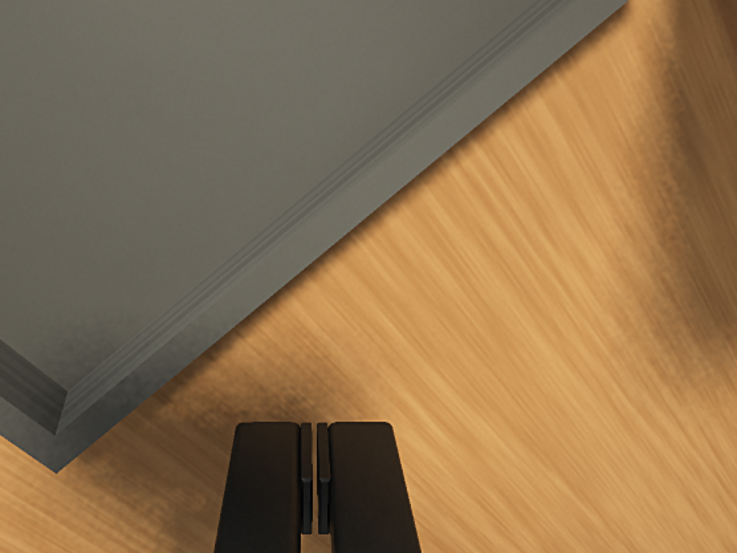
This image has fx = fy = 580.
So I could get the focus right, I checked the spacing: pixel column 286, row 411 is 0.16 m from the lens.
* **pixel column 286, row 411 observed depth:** 0.16 m
